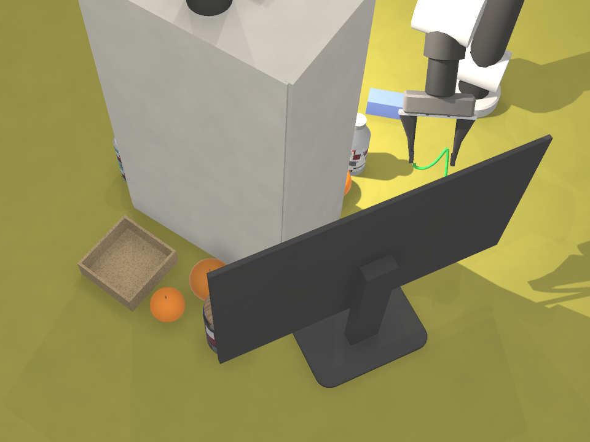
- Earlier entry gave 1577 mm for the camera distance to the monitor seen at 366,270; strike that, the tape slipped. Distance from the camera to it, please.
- Roughly 1273 mm.
